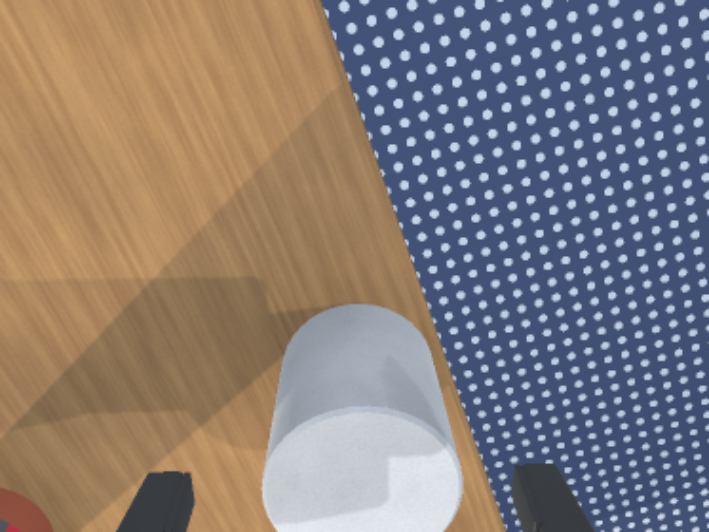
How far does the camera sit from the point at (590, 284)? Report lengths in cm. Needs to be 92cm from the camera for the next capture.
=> Around 111.3cm.
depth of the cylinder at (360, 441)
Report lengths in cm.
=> 18.1cm from the camera.
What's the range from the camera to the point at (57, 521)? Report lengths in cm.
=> That's 27.9cm.
